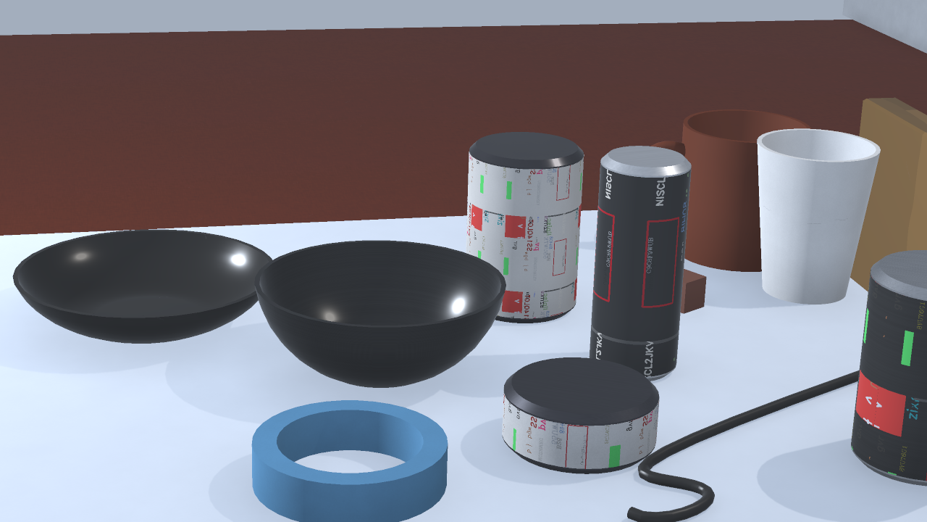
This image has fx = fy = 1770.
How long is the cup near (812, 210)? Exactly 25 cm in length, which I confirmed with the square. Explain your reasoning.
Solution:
Real size ≈ 25.0 cm (as stated)
No estimate is needed, so the answer is 25.0 cm.
